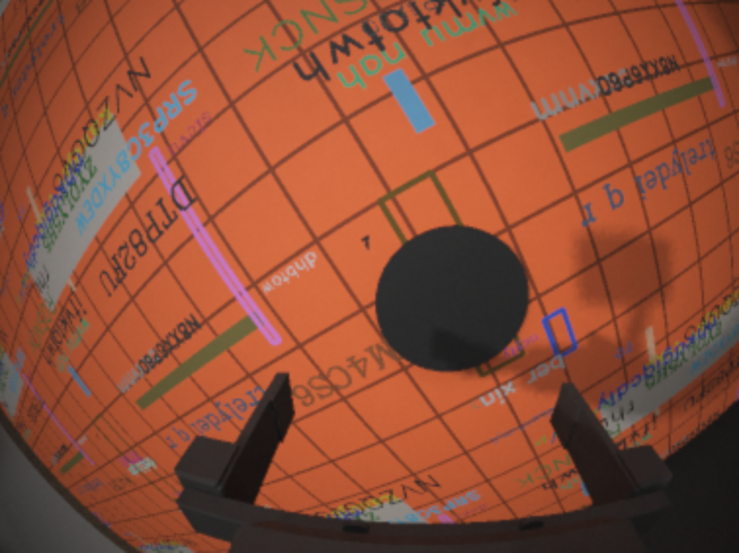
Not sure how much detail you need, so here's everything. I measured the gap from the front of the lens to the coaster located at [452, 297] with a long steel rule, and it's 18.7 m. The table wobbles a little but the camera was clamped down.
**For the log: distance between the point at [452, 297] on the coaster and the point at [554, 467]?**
20.4 cm

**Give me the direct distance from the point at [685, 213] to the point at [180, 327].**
37.1 cm

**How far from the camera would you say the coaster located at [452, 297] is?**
I think there's been a mix-up: it looks like 18.7 cm, not 18.7 m.

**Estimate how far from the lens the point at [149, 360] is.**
22.2 cm

